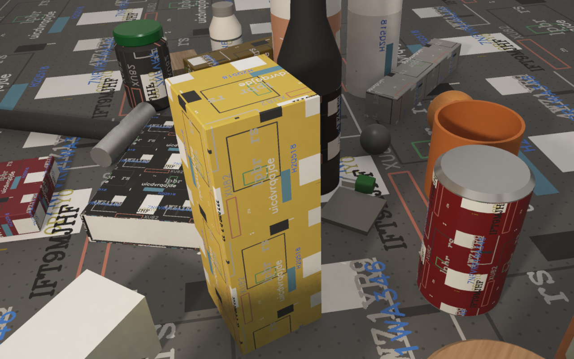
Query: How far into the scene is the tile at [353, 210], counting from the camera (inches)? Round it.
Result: 19 inches
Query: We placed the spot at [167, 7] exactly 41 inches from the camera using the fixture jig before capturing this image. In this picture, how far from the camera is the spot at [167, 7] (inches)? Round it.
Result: 41 inches
